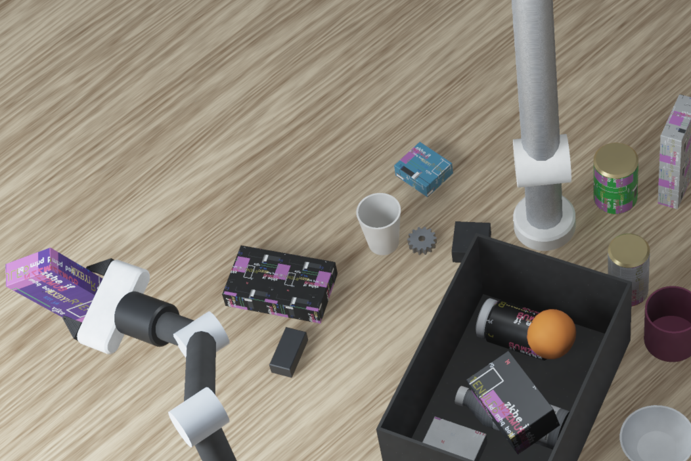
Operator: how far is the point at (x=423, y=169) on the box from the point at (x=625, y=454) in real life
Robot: ~0.65 metres
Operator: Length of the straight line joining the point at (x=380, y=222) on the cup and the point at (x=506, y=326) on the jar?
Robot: ~0.32 metres
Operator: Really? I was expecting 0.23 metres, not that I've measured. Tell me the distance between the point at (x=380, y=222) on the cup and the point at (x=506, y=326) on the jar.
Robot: ~0.32 metres
